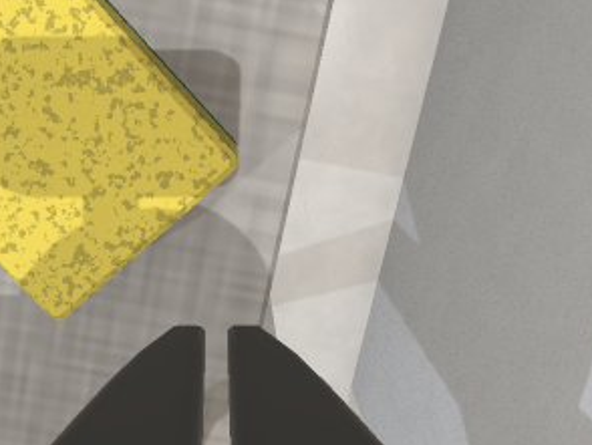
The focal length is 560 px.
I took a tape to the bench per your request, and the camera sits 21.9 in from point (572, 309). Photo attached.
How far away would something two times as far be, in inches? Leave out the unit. 43.8
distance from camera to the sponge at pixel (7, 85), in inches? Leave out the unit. 5.3
